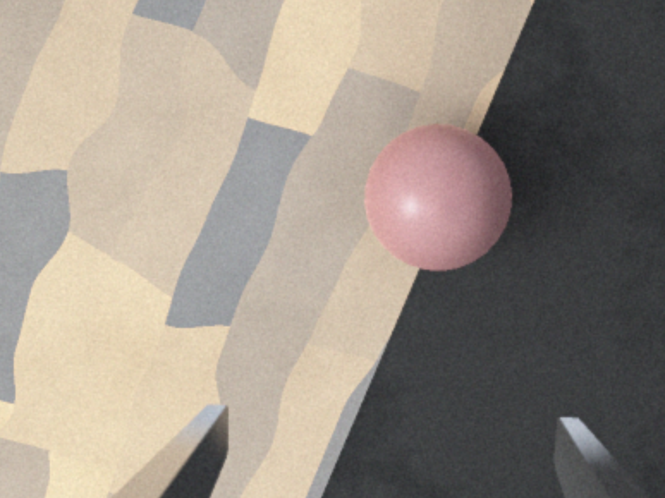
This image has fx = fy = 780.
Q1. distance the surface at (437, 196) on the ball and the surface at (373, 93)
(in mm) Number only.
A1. 49

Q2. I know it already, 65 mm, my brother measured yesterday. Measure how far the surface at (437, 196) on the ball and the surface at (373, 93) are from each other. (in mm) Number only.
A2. 65

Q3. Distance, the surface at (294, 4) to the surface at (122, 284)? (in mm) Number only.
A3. 130

